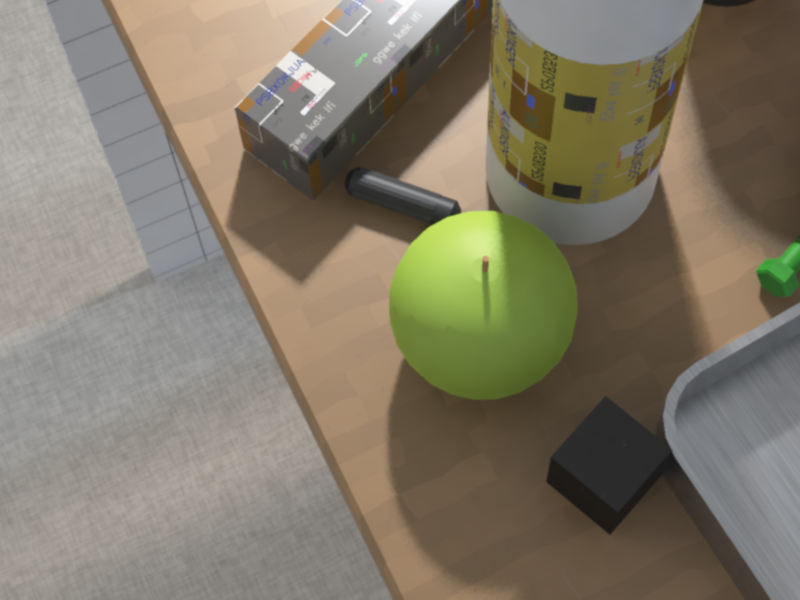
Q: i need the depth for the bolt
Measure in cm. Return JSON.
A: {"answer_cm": 70}
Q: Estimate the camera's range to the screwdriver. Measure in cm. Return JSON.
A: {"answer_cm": 70.8}
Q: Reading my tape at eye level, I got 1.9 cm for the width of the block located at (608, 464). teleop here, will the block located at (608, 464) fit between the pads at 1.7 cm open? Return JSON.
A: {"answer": false}
